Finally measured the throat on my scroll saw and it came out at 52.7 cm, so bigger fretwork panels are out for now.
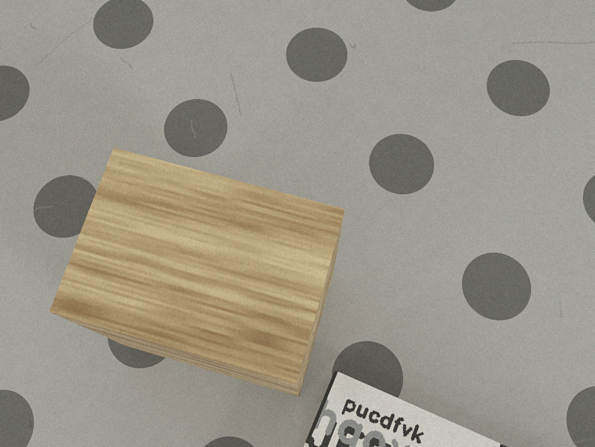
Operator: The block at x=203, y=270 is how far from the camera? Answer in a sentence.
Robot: The distance between the lens and the block at x=203, y=270 is 16.1 cm.
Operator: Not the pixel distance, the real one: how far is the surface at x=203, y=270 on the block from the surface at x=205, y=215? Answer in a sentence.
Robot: The vector from the surface at x=203, y=270 on the block to the surface at x=205, y=215 has a length of 1.4 cm.
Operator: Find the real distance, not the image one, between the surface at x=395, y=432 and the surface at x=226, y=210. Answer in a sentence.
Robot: A straight line from the surface at x=395, y=432 to the surface at x=226, y=210 would be 8.8 cm long.
